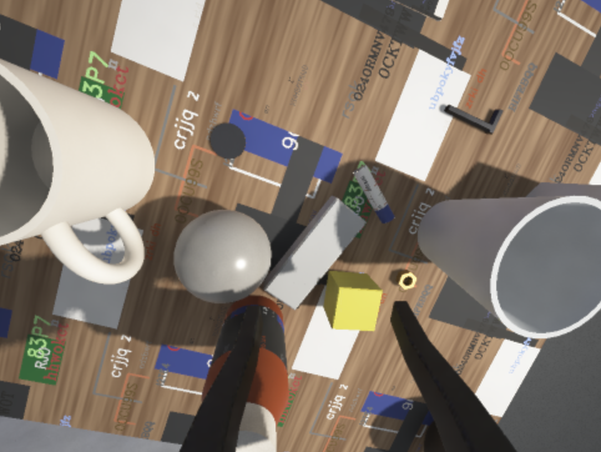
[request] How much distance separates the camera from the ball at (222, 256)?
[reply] roughly 135 mm
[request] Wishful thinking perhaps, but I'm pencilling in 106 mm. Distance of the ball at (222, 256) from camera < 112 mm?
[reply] nope
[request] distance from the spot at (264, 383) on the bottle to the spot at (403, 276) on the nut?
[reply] roughly 130 mm
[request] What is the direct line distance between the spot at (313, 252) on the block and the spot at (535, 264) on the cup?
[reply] roughly 142 mm
